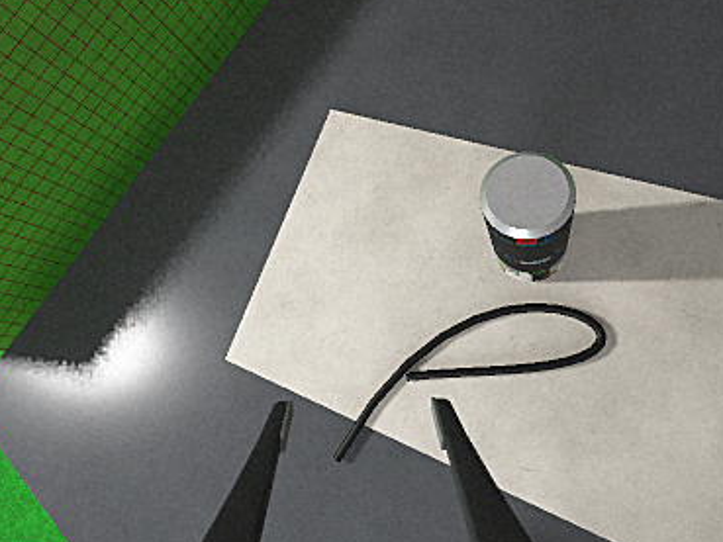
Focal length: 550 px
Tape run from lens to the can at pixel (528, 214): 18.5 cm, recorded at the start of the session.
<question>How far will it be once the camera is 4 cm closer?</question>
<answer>That comes to 14.5 cm.</answer>
